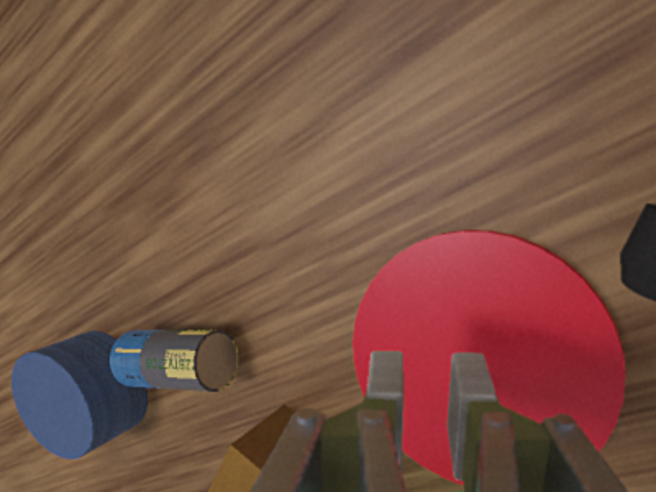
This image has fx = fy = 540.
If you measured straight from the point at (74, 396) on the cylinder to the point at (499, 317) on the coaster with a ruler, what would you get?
19.5 cm
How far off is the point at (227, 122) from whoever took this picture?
22.1 cm
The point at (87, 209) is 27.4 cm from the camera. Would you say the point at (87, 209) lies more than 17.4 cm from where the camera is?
yes
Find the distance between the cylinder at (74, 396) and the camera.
25.6 cm
